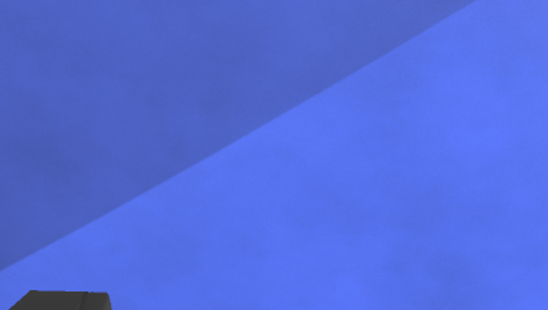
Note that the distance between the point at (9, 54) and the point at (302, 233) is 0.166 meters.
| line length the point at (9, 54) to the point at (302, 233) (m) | 0.166 |
